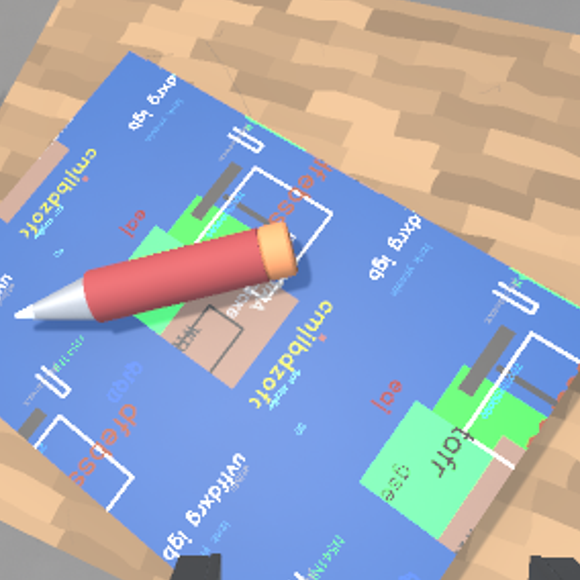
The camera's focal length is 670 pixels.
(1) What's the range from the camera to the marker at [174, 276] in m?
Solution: 0.219 metres
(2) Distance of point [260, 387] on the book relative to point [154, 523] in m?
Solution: 0.055 metres
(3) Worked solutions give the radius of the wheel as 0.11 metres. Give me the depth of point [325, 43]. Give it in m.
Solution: 0.282 metres
